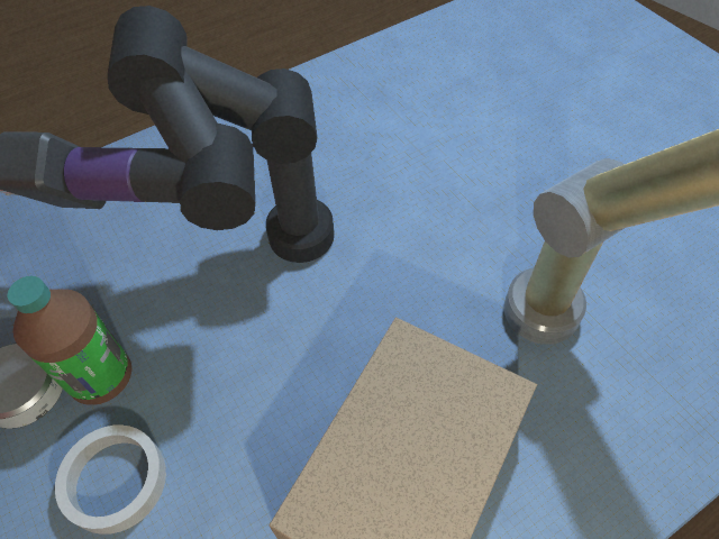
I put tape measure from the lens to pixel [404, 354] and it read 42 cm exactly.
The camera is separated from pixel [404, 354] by 42 cm.
